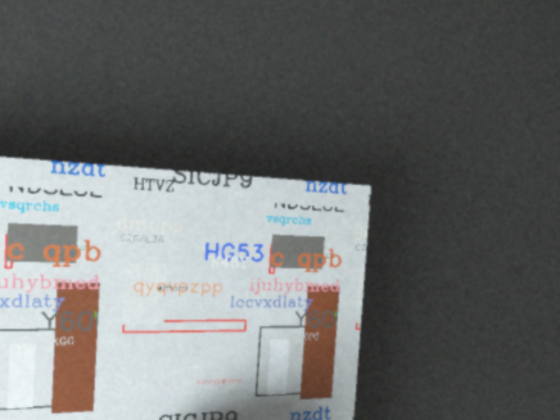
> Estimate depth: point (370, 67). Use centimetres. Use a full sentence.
Measured from the camera, point (370, 67) is 18.7 centimetres away.
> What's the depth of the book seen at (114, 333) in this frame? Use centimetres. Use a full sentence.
The book seen at (114, 333) has a depth from the camera of 14 centimetres.
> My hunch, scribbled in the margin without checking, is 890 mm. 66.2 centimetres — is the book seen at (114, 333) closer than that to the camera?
yes
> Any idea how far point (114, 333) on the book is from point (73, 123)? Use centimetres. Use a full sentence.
The segment joining point (114, 333) on the book and point (73, 123) has a length of 5.8 centimetres.
